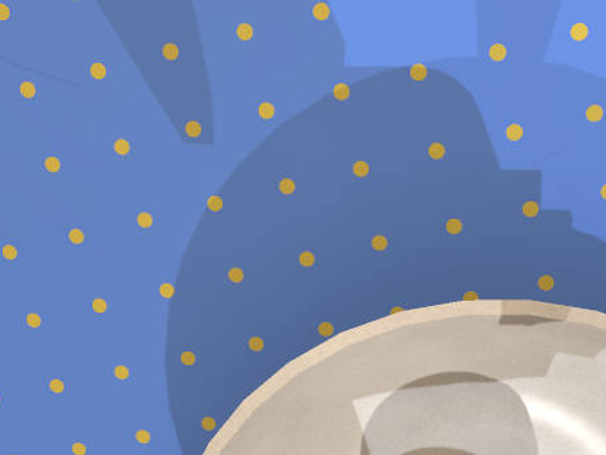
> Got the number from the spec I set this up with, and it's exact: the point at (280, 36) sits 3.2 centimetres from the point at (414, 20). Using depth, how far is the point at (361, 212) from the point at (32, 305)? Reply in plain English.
A straight line from the point at (361, 212) to the point at (32, 305) would be 9.1 centimetres long.
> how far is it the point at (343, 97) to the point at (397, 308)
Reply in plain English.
The segment joining the point at (343, 97) and the point at (397, 308) has a length of 5.4 centimetres.
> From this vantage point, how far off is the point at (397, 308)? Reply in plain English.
The depth of the point at (397, 308) is 17.8 centimetres.
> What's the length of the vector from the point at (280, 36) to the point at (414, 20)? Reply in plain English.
Measured in 3D, the distance from the point at (280, 36) to the point at (414, 20) is 3.2 centimetres.
